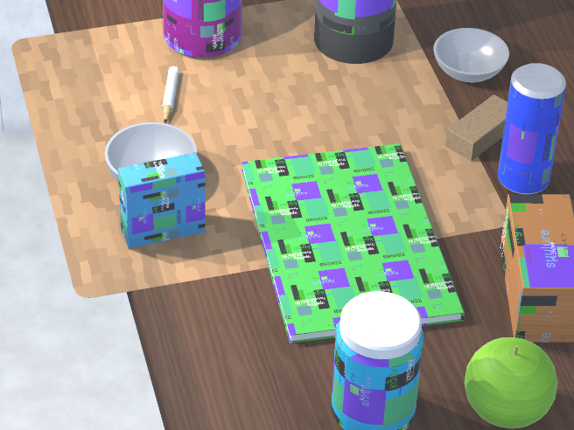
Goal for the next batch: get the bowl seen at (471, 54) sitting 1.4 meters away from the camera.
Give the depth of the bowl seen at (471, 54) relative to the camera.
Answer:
approx. 2.04 meters
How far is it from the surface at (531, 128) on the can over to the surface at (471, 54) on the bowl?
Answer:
approx. 0.24 meters
